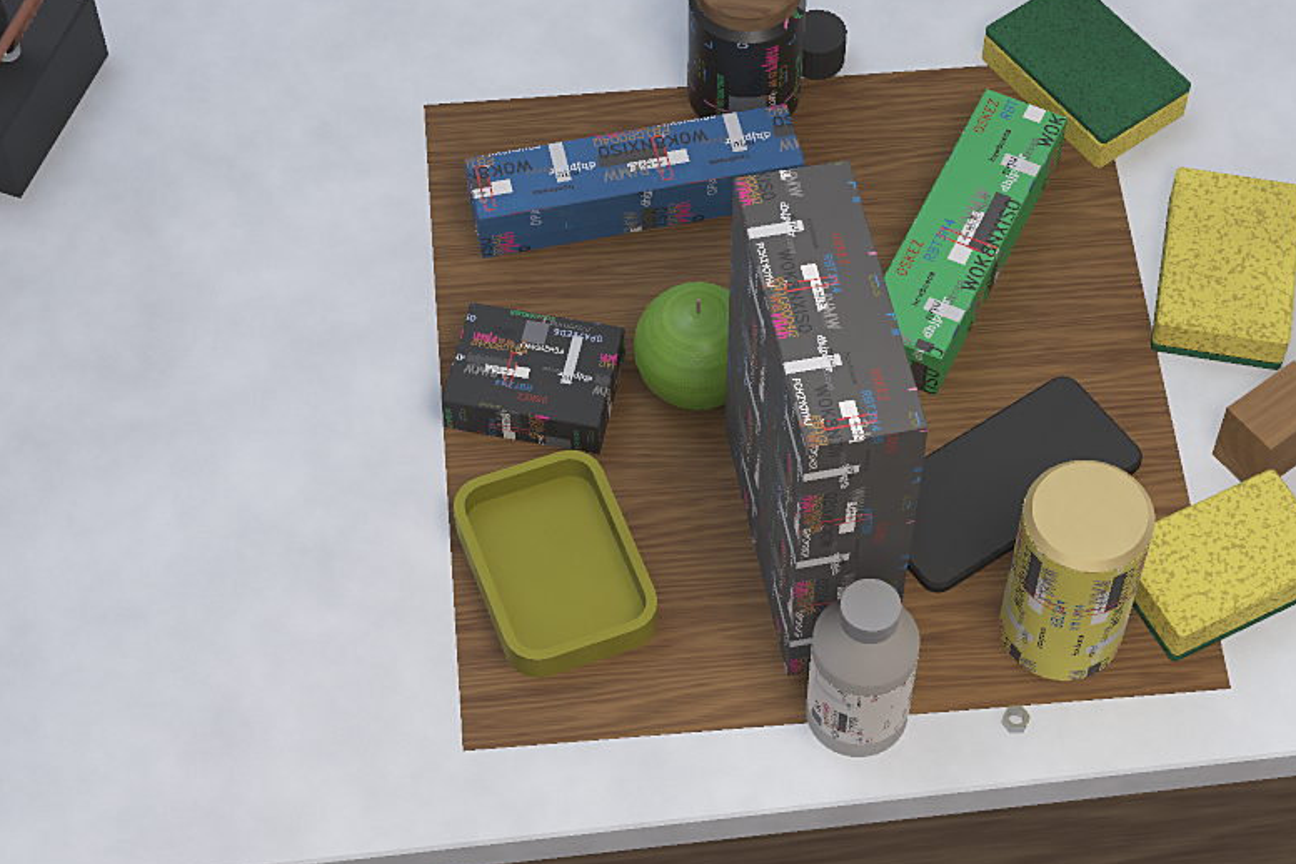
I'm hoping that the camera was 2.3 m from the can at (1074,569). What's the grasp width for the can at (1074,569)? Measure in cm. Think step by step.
Depth: about 138.3 cm
Endpoints: (1012, 554), (1137, 586)
Size in pixels = sqrt((1137 - 1012)^2 + (586 - 554)^2) = 129 px
Focal length: about 2740 px
True size = depth * size in pixels / focal length = 138.3 * 129 / 2740 = 6.5 cm
